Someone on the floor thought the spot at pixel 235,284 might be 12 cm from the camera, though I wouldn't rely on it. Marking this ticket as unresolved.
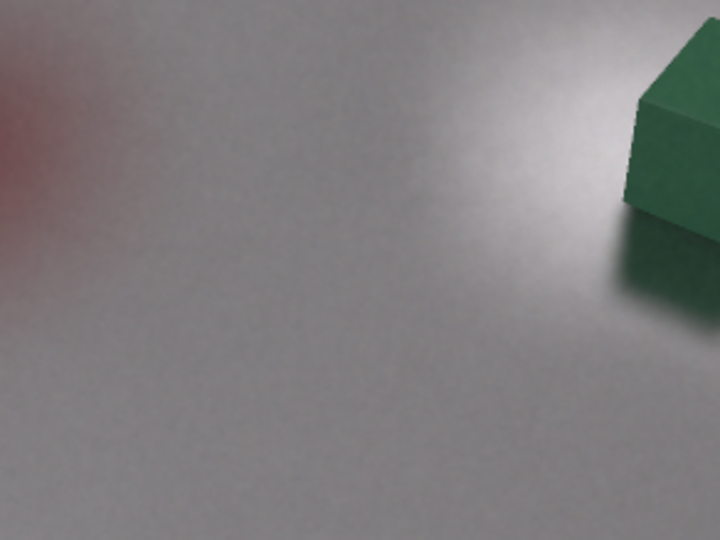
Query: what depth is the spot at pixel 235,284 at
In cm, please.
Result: 20.5 centimetres
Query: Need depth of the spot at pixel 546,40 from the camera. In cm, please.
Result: 24.6 centimetres
